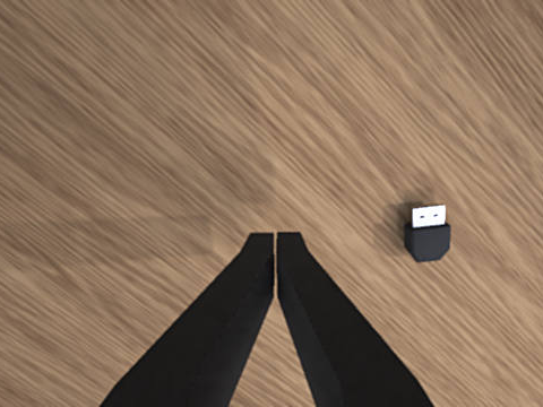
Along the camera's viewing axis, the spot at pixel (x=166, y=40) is 0.137 m out.
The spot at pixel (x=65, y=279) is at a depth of 0.169 m.
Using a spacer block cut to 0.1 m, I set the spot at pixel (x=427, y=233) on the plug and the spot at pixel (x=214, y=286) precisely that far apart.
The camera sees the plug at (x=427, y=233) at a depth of 0.145 m.
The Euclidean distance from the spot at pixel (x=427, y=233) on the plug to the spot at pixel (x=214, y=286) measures 0.1 m.
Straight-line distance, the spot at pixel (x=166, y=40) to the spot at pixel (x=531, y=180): 0.17 m.
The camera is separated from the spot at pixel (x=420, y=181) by 0.149 m.
